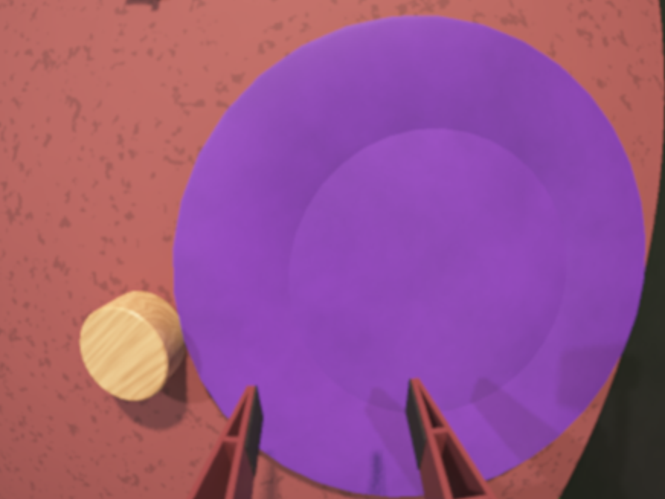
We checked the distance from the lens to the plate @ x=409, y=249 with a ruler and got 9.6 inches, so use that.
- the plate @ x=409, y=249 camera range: 9.6 inches
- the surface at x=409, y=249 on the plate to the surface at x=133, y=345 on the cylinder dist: 7.1 inches
